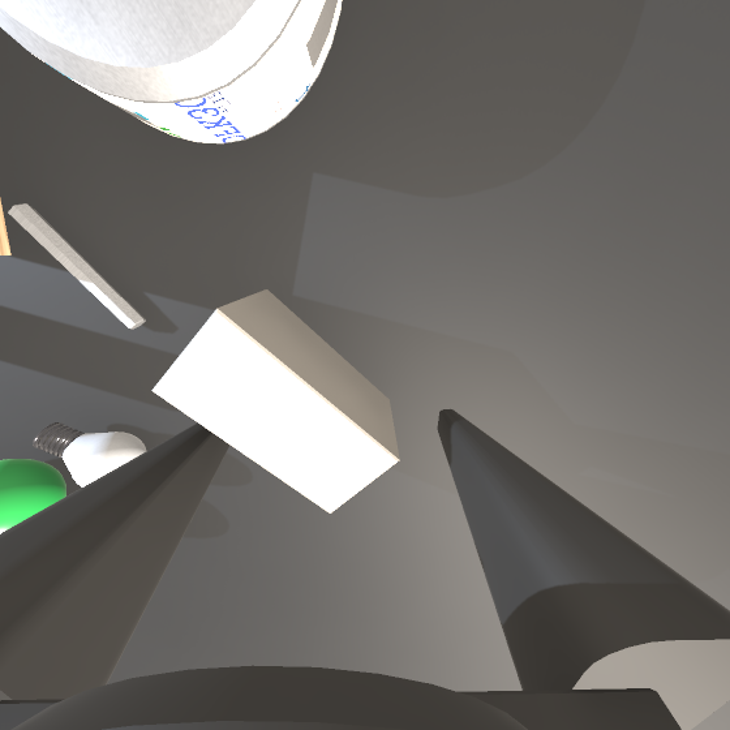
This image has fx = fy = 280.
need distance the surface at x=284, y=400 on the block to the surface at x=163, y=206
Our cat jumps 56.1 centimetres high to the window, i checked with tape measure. 8.4 centimetres
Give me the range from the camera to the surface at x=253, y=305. 8.9 centimetres
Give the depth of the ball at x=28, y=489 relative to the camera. 12.1 centimetres
